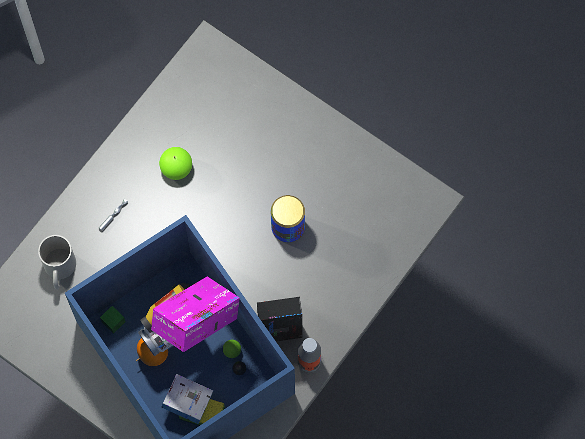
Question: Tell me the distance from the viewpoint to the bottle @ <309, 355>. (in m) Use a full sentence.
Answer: The distance between the lens and the bottle @ <309, 355> is 3.97 m.

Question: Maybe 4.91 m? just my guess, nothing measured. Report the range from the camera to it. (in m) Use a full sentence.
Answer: Relative to the camera, the bottle @ <309, 355> sits at a depth of 3.97 m.

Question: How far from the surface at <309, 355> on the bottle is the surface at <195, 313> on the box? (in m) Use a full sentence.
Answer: The straight-line distance between the surface at <195, 313> on the box and the surface at <309, 355> on the bottle is 0.28 m.

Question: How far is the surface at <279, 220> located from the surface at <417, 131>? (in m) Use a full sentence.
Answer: As the crow flies, the surface at <279, 220> to the surface at <417, 131> is 1.16 m.

